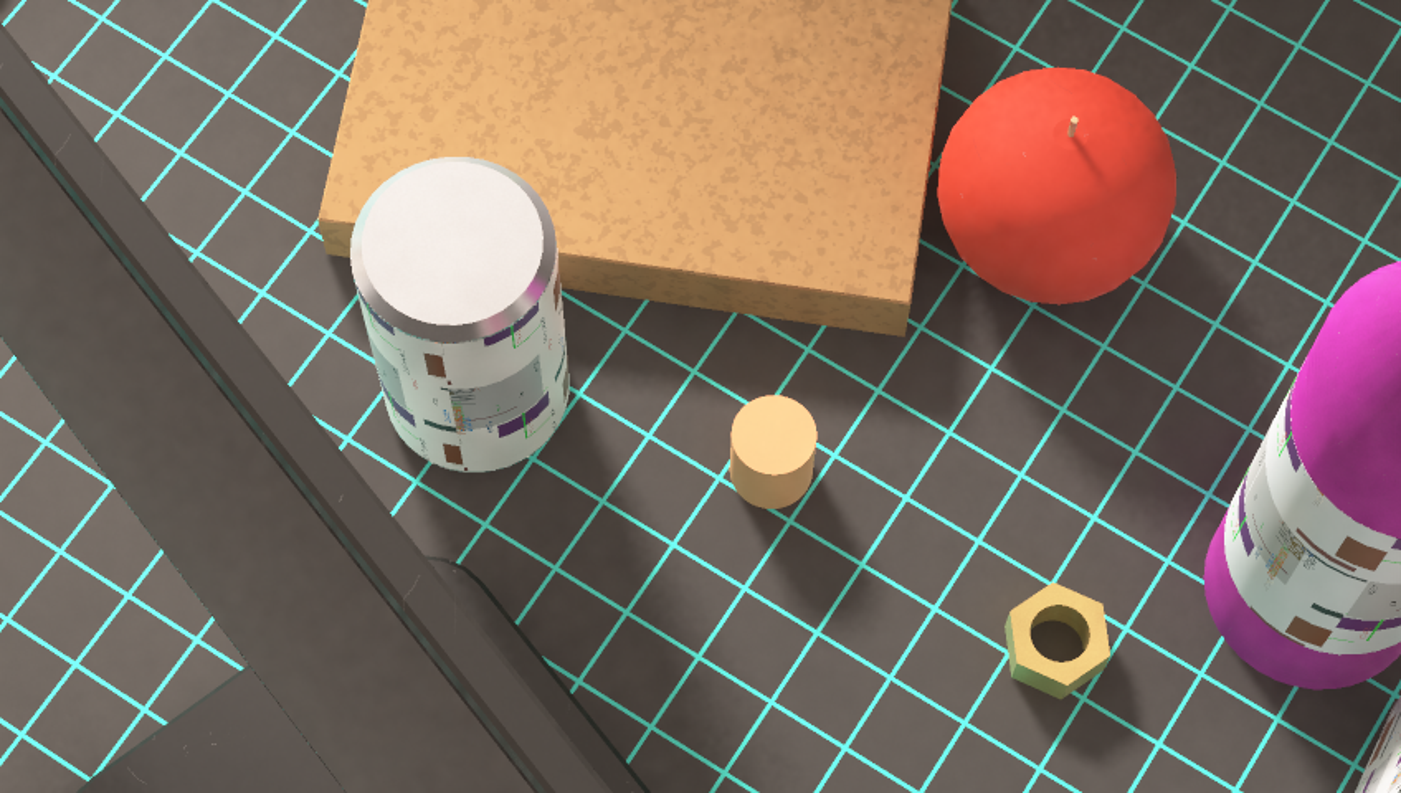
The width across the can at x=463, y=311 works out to 63 mm.
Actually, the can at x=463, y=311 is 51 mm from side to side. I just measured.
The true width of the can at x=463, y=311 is 51 mm.
